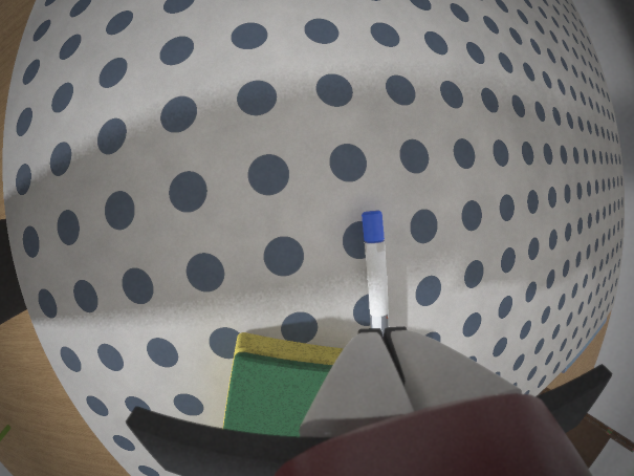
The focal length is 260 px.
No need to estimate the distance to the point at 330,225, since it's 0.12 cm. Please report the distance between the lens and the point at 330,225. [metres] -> That 0.12 cm doesn't fit this picture. I'd estimate 0.12 m.
